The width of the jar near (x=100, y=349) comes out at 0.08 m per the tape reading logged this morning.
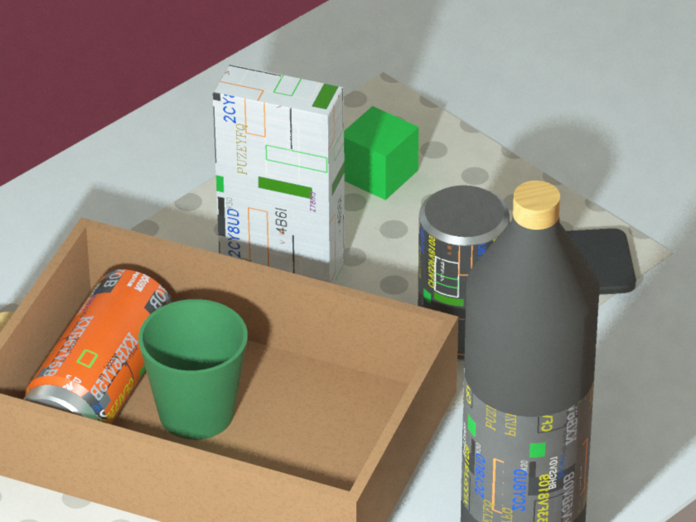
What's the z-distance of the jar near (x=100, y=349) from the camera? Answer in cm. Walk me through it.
Actual span = 8.0 cm (your figure)
Edge pixels: (68, 326), (142, 374)
Span in pixels = √((142 - 68)² + (374 - 326)²) = 88 px
Focal length ≈ 3320 px
Depth = focal length × actual span / span in pixels = 3320 × 8.0 / 88 = 301.8 cm
